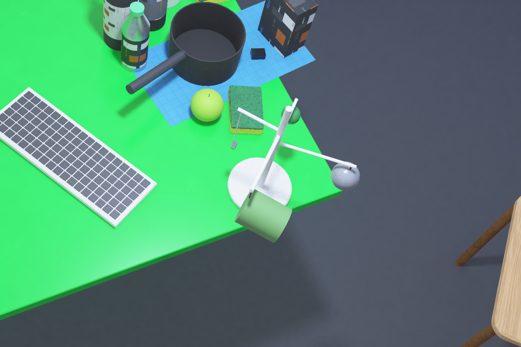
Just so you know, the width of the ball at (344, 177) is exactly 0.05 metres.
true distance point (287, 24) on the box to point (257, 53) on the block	0.1 metres.
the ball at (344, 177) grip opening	0.05 metres.
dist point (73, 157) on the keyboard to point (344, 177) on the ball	0.52 metres.
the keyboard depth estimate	1.48 metres.
